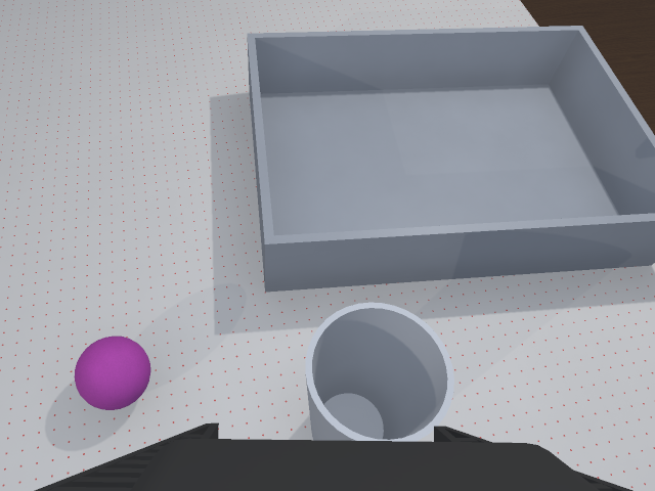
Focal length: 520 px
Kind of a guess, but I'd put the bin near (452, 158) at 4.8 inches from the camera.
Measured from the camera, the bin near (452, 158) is 17.7 inches away.
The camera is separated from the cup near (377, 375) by 11.9 inches.
